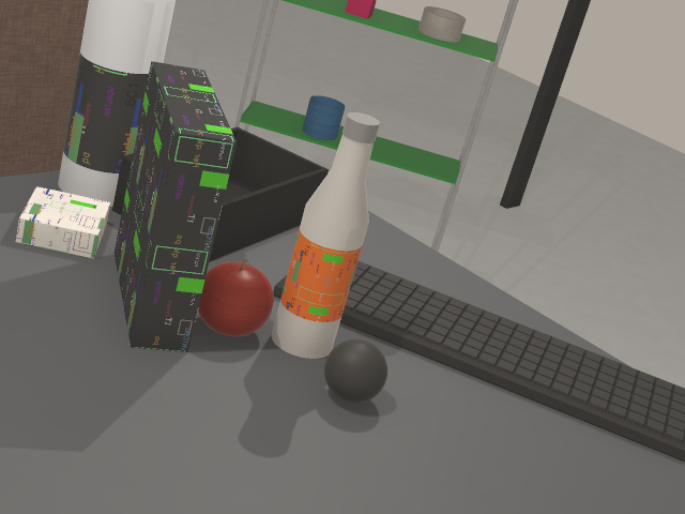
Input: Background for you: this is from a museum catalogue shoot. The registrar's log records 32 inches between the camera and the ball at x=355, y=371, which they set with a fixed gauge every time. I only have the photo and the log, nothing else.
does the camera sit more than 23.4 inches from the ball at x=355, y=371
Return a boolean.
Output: true
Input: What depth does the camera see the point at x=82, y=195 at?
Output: 40.3 inches
